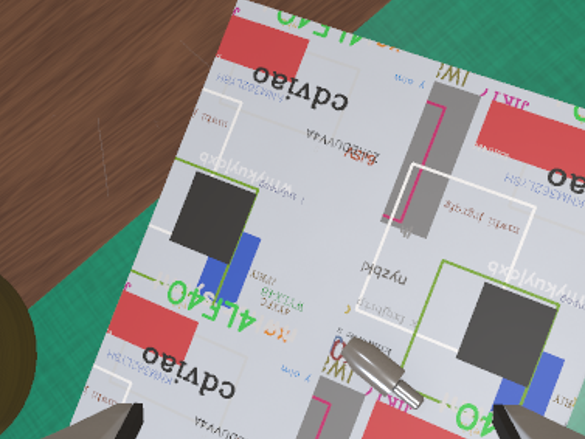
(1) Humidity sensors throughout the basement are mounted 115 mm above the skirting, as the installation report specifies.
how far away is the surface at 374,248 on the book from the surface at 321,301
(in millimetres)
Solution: 27 mm
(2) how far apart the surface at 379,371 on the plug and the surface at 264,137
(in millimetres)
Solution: 97 mm
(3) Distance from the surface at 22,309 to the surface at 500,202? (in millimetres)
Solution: 196 mm
